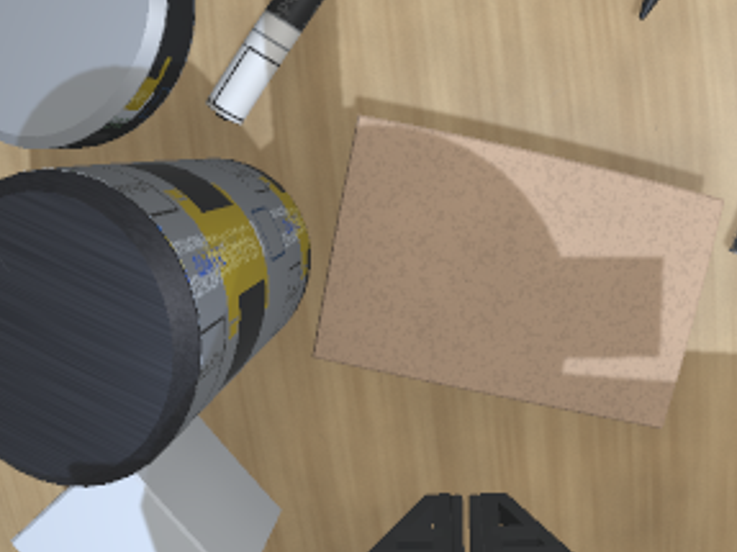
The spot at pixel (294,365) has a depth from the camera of 26.6 cm.
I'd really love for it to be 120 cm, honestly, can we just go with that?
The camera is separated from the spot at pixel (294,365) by 26.6 cm.
